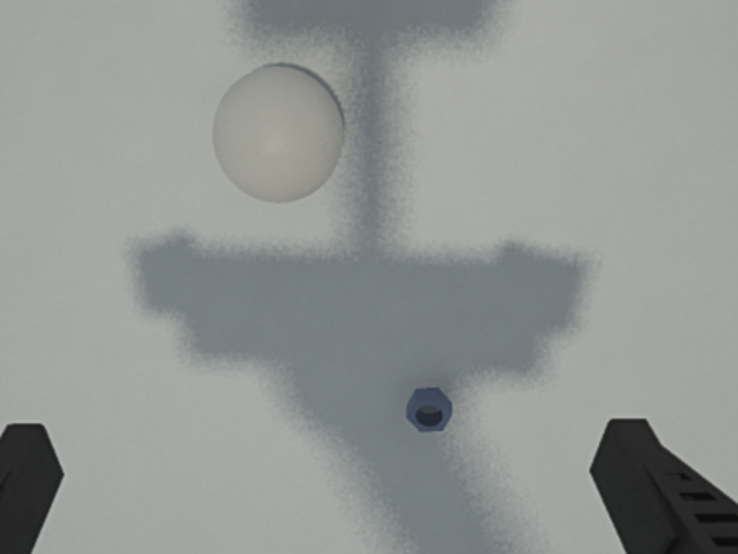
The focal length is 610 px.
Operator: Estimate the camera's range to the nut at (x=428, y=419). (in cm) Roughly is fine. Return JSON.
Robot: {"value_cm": 25}
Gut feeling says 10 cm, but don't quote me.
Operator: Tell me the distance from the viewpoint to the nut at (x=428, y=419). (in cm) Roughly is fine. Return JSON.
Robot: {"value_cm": 25}
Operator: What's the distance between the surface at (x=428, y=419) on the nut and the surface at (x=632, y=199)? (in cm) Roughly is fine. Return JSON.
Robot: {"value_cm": 11}
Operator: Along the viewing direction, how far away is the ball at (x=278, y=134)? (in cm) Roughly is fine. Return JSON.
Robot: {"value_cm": 17}
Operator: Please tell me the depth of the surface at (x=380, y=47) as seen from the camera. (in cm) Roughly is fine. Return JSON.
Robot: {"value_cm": 19}
